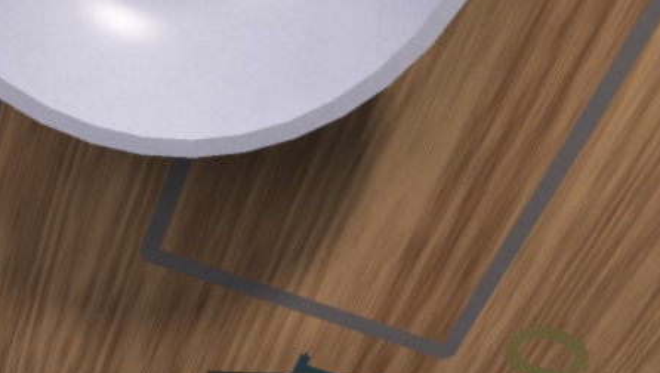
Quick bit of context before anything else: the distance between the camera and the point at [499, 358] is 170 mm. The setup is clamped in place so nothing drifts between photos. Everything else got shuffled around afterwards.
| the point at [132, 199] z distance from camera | 146 mm |
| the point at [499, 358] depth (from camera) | 170 mm |
